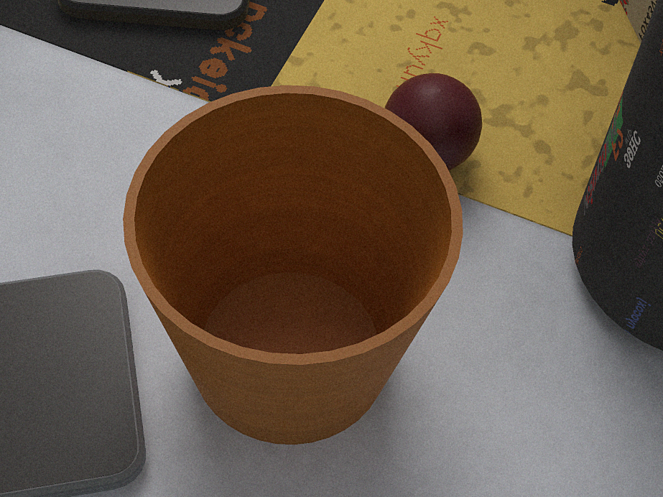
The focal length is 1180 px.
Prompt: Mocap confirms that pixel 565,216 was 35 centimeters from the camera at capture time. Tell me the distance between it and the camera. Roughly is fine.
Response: It's 35 centimeters away.

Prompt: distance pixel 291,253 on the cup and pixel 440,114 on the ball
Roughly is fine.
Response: Straight line: 6 centimeters.

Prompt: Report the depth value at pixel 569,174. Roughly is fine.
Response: The depth is 36 centimeters.

